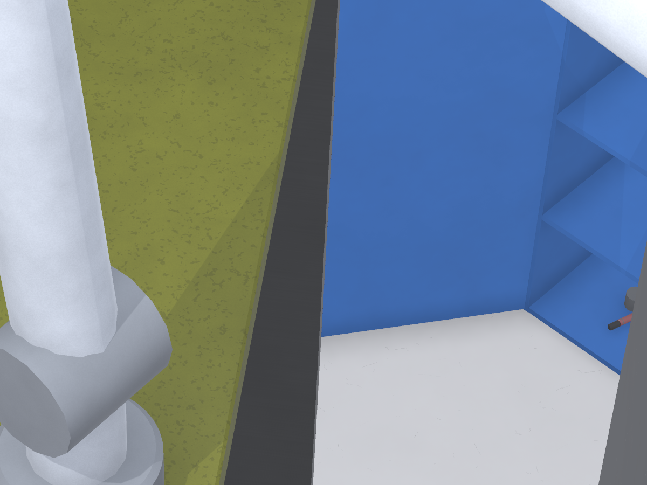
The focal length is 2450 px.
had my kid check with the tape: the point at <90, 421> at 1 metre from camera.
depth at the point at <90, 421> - 1 metre
